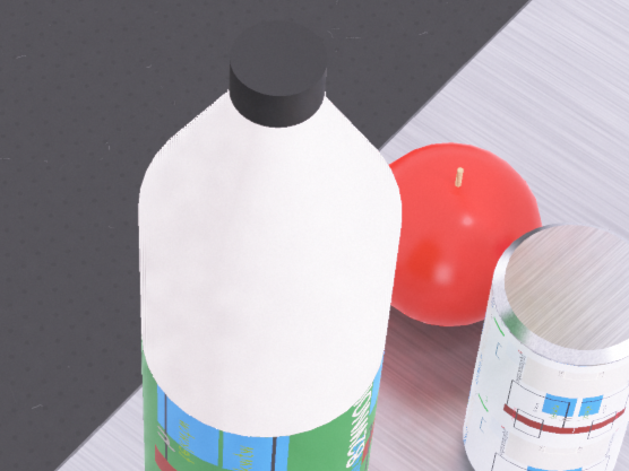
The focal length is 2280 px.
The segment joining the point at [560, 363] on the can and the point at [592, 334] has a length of 1.6 cm.
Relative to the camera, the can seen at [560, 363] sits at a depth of 86.7 cm.
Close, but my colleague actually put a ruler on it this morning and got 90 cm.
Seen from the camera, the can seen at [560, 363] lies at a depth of 90 cm.
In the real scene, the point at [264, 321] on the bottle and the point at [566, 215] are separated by 35.6 cm, point to point.
